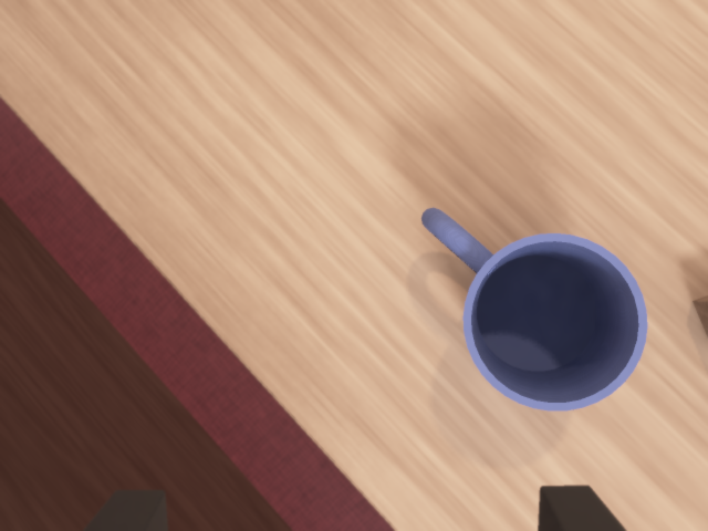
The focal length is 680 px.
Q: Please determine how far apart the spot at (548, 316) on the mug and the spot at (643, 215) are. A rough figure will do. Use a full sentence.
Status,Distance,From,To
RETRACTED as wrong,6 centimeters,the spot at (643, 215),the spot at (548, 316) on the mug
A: The vector from the spot at (548, 316) on the mug to the spot at (643, 215) has a length of 7 centimeters.
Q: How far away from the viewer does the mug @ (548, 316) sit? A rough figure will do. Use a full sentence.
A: The camera sees the mug @ (548, 316) at a depth of 34 centimeters.
